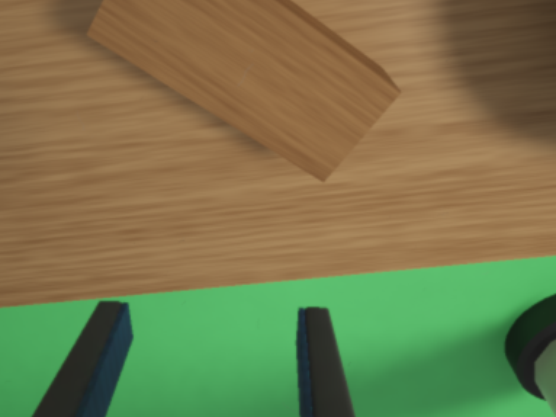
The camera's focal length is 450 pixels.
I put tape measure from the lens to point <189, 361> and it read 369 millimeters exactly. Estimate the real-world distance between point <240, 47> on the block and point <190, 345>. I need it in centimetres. 24.7
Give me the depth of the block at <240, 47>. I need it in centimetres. 19.3
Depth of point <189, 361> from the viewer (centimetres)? 36.9
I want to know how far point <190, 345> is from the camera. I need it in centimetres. 35.9
